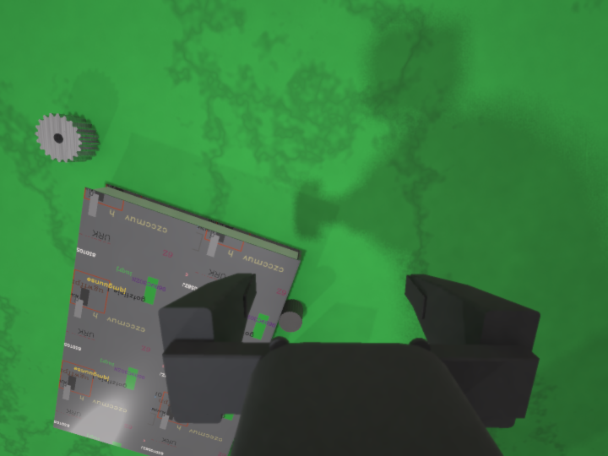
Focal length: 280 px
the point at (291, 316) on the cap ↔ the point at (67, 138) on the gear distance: 21.2 centimeters
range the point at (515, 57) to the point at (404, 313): 20.8 centimeters
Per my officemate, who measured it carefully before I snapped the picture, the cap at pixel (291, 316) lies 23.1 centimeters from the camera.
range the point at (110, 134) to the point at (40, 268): 14.2 centimeters
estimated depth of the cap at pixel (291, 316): 23.1 centimeters
